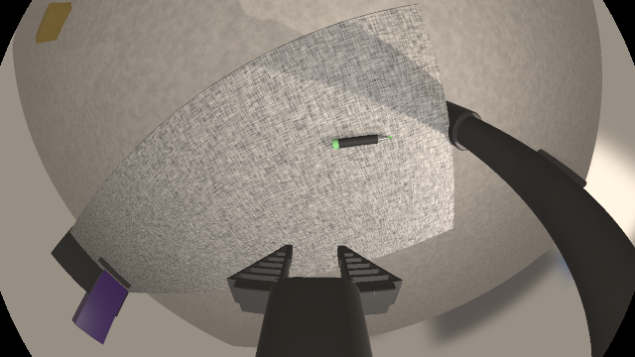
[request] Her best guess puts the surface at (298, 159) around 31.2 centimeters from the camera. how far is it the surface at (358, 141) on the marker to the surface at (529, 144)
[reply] about 225.5 centimeters
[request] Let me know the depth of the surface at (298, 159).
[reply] about 40.3 centimeters
